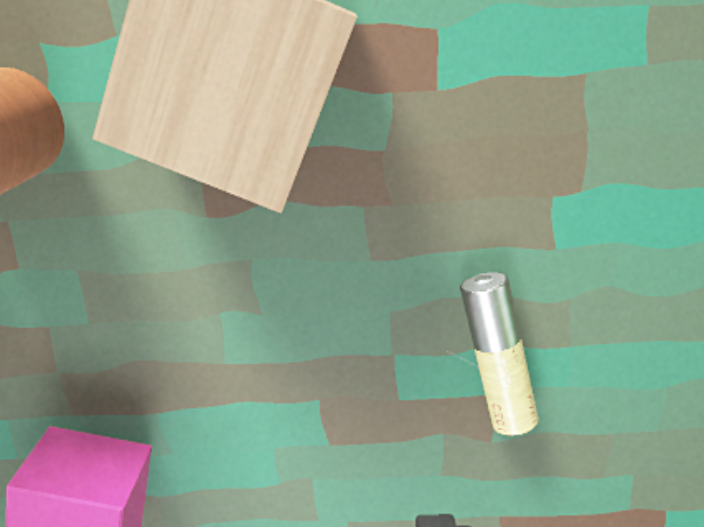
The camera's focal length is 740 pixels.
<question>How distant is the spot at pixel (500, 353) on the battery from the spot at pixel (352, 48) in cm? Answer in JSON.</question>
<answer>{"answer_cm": 9.6}</answer>
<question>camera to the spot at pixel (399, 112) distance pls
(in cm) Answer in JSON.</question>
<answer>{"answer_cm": 21}</answer>
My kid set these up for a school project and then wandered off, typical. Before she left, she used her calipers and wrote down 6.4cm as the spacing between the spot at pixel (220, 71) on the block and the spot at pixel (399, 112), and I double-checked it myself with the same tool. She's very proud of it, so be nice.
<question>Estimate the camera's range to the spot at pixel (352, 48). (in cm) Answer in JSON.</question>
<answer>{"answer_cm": 20.6}</answer>
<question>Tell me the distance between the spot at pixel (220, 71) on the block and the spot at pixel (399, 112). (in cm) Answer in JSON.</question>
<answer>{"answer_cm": 6.4}</answer>
